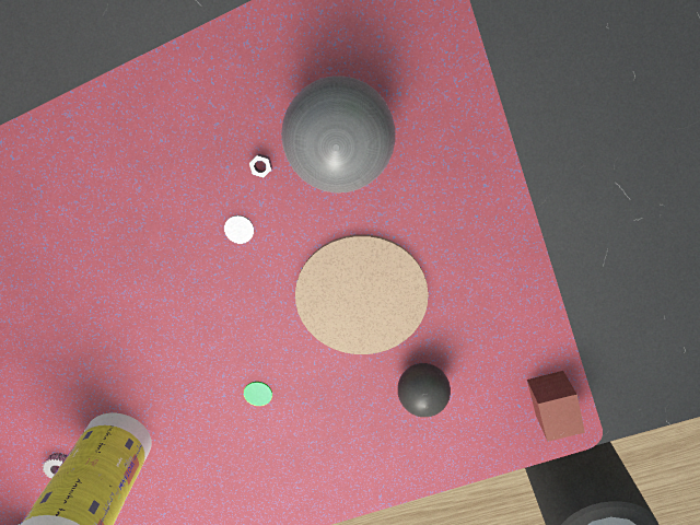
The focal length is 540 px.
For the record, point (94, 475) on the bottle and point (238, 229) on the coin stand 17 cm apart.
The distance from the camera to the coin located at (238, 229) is 31 cm.
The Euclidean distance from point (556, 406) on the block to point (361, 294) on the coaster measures 14 cm.
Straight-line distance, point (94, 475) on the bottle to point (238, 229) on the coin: 17 cm.
